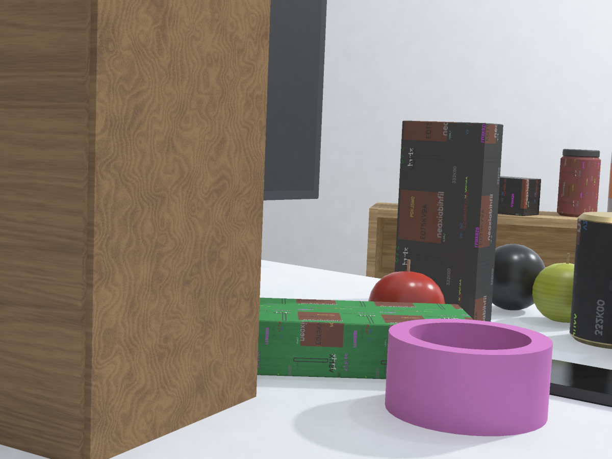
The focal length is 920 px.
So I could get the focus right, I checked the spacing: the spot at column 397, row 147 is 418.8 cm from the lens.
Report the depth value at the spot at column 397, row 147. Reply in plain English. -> 418.8 cm.
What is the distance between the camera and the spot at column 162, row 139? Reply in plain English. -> The depth is 61.9 cm.
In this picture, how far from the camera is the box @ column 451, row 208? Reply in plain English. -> Depth: 103.3 cm.
